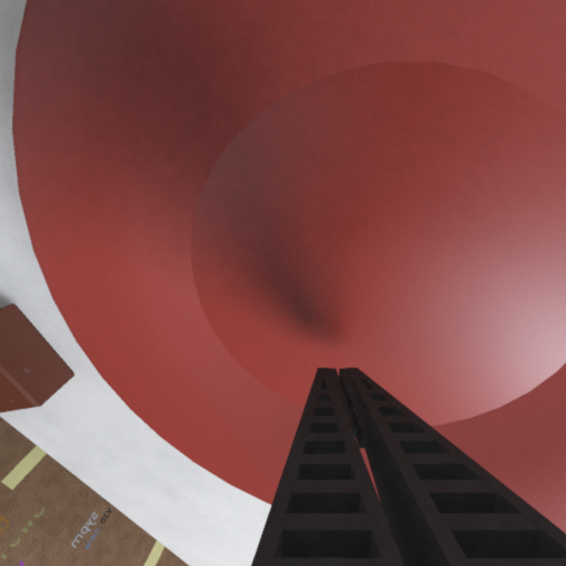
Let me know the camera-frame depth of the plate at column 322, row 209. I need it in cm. Maybe 9.5 cm.
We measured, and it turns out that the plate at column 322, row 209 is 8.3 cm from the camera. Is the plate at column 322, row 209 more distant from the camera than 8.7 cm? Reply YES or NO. NO
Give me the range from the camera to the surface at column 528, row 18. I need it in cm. It's 5.6 cm away.
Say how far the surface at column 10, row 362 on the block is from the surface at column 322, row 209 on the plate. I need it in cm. I get 14.1 cm.
